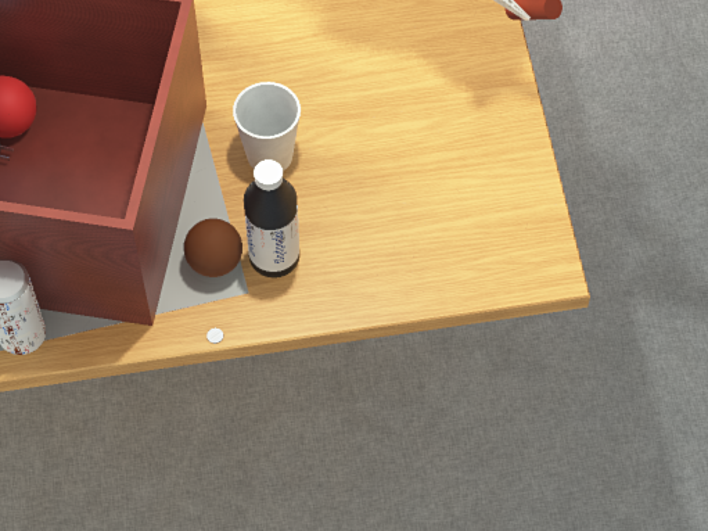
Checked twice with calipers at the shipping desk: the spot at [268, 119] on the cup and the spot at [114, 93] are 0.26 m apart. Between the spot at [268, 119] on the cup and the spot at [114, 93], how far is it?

Straight line: 0.26 m.

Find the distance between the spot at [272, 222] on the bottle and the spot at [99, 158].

0.39 m

